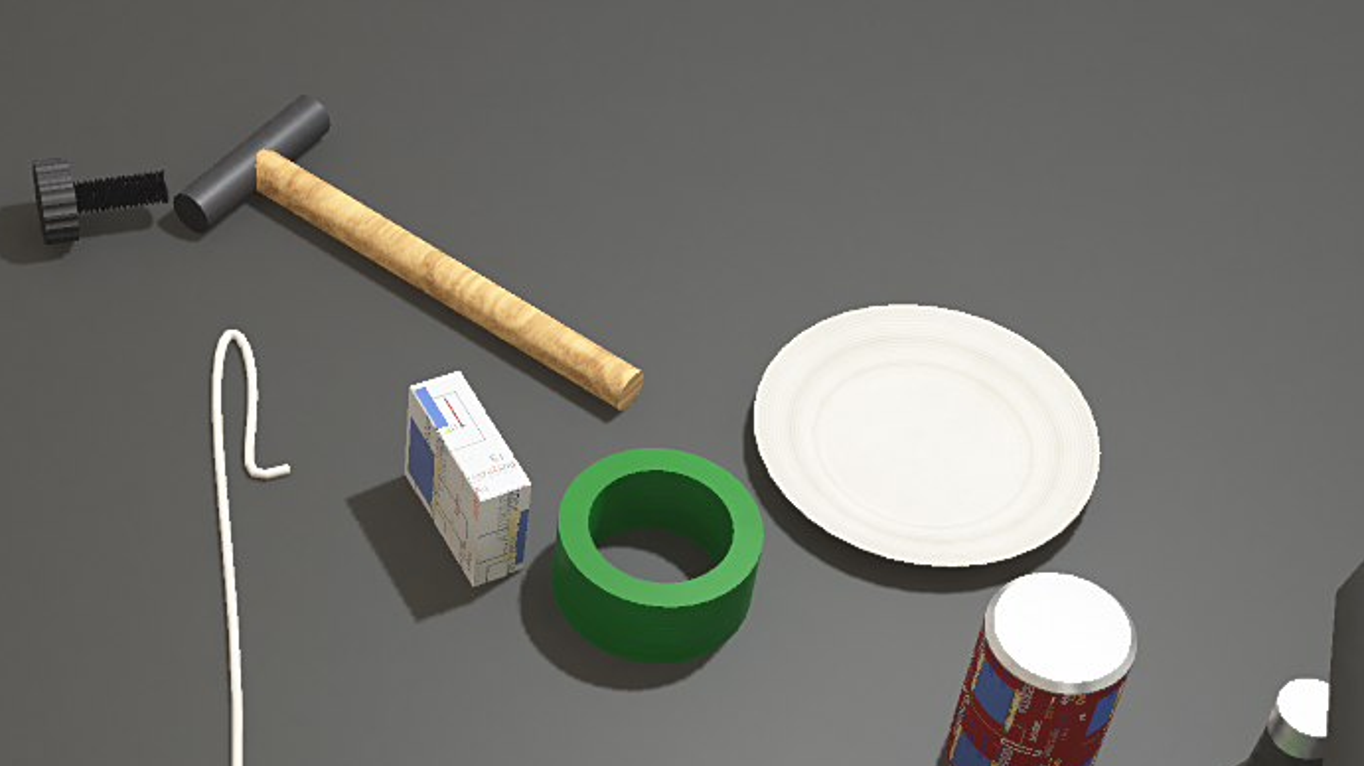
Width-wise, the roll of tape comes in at 0.1 metres.
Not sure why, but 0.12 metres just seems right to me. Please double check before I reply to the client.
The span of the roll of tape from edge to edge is 0.1 metres.
